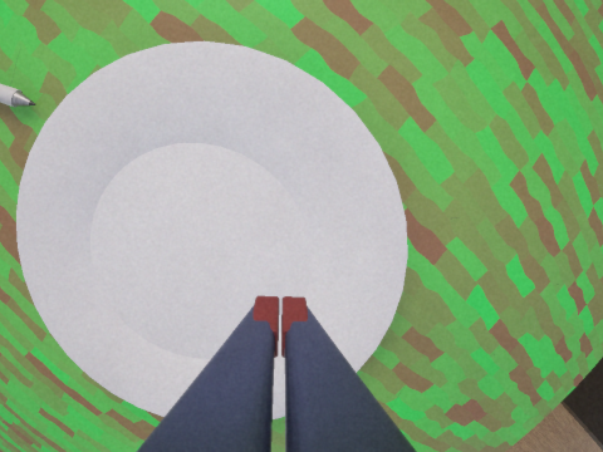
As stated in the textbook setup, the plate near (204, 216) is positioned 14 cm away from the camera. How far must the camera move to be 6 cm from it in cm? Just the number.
8
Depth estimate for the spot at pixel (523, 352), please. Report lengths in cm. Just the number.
18.1
